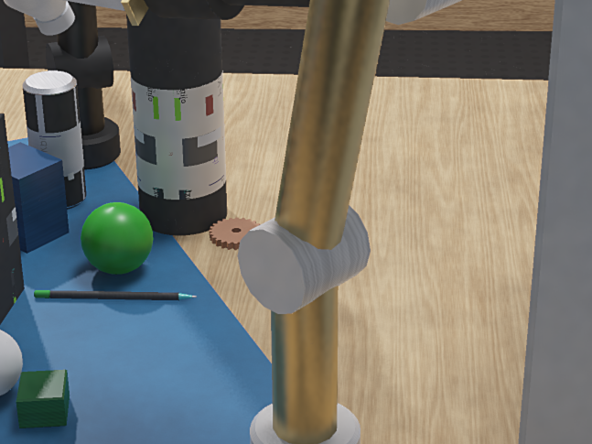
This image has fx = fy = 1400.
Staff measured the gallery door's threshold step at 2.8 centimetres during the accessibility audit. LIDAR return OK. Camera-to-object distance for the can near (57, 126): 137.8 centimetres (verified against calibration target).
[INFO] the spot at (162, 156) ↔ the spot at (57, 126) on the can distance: 11.9 centimetres
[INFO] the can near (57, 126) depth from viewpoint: 137.8 centimetres
